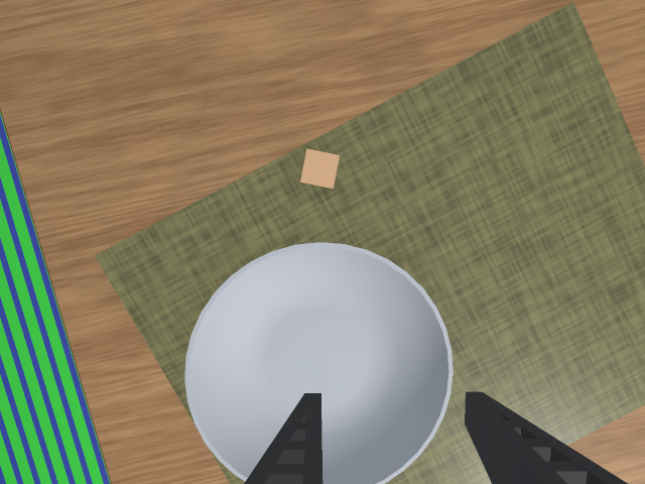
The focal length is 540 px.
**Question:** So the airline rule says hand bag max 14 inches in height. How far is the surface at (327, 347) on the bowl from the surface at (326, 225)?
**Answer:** That's roughly 4 inches.

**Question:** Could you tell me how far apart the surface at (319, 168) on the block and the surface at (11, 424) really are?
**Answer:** Somewhere around 49 inches.

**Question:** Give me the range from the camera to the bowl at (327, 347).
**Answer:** Depth: 16 inches.

